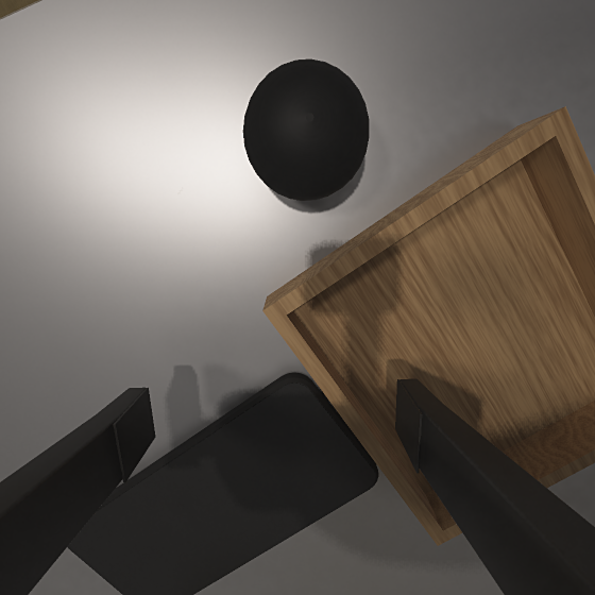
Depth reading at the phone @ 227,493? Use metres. It's roughly 0.162 metres from the lens.
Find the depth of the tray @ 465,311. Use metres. Roughly 0.147 metres from the viewpoint.
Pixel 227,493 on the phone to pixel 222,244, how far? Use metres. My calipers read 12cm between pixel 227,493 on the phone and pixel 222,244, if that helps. It comes to 0.12 metres.
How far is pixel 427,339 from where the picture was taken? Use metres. The depth is 0.146 metres.
